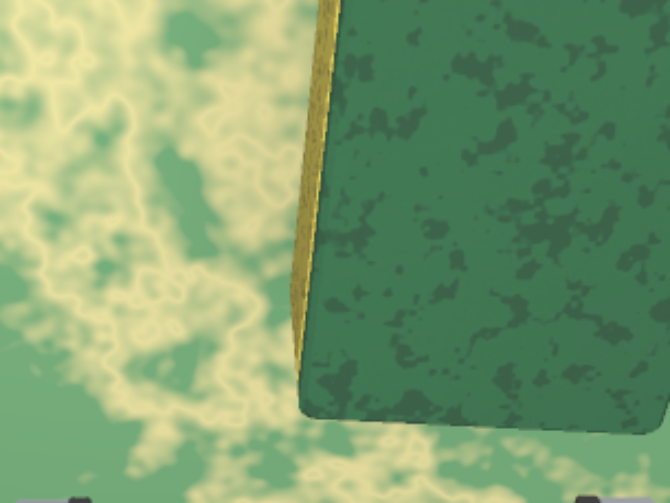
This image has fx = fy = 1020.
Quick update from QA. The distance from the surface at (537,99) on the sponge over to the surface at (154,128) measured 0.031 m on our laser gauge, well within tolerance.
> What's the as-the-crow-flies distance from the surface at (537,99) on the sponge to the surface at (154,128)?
0.031 m
